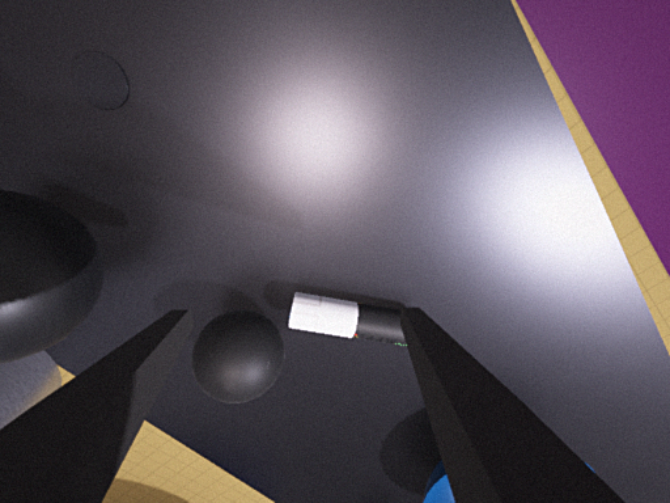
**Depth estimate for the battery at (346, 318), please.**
0.16 metres.

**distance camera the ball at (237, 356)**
0.141 metres.

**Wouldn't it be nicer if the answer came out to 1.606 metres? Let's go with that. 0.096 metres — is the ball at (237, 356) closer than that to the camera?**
No.

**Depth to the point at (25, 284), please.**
0.109 metres.

